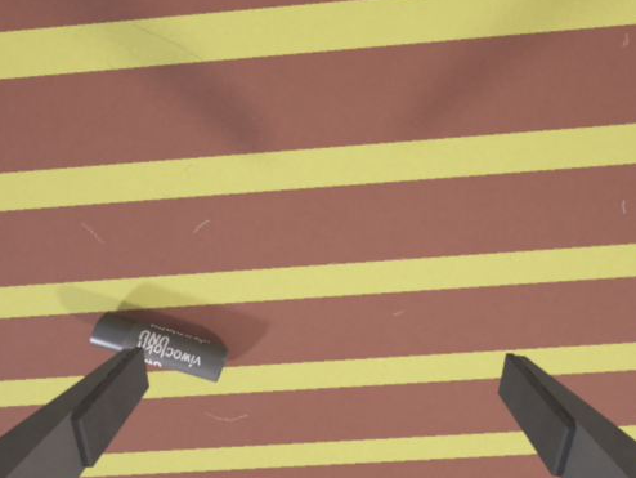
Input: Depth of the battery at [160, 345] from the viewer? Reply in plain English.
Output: Depth: 14.1 cm.
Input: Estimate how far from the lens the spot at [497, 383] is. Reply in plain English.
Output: Its depth is about 15.7 cm.
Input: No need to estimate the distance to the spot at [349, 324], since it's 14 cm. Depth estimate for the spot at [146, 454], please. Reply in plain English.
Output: The camera is 15.9 cm from the spot at [146, 454].
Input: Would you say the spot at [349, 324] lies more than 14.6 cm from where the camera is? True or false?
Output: False.
